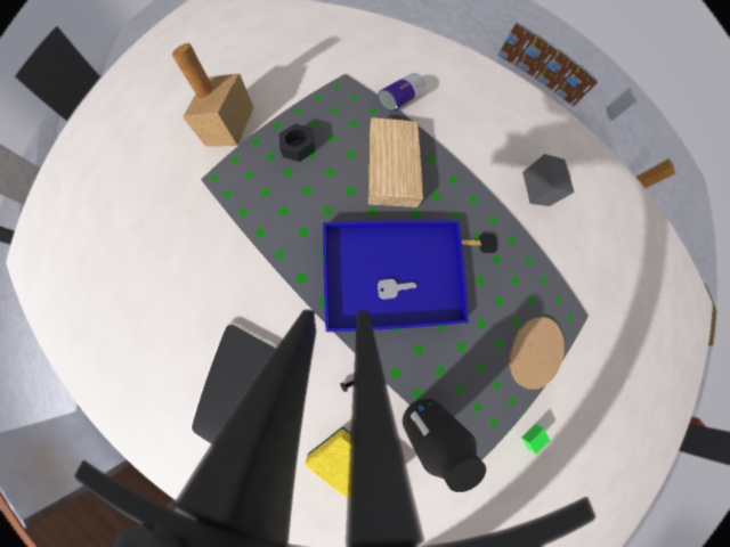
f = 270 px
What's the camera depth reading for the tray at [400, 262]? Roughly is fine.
roughly 28 cm
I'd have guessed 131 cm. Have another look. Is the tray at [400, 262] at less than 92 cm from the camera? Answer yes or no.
yes
